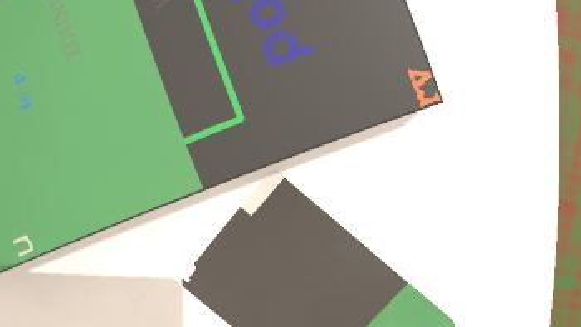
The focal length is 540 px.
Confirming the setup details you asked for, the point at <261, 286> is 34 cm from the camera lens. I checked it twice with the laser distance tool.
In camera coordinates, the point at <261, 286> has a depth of 34 cm.
